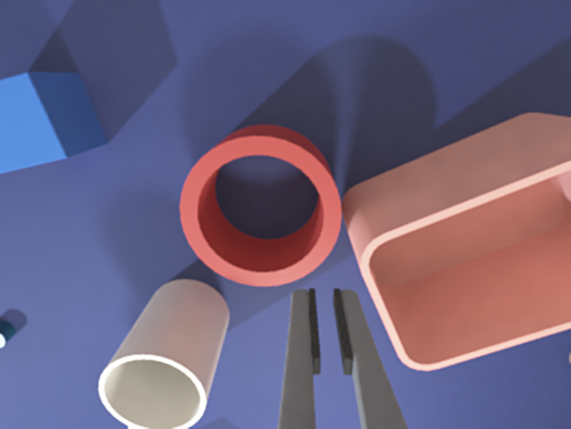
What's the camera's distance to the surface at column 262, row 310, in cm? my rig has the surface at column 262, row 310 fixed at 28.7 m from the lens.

It looks closer to 28.7 centimetres, so I'd double-check that 28.7 m.

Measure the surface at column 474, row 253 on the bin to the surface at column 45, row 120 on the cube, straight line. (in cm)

29.6 centimetres.

